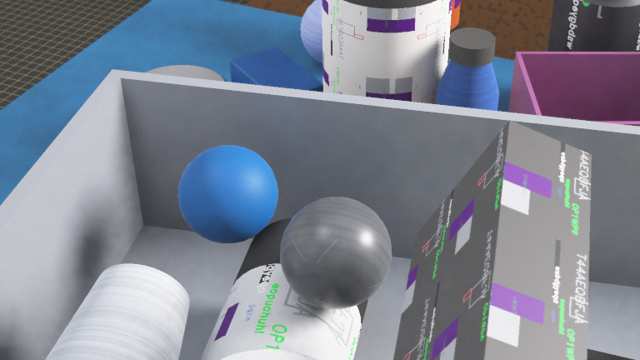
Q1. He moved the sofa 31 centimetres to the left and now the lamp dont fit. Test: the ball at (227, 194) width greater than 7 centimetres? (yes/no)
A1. No.

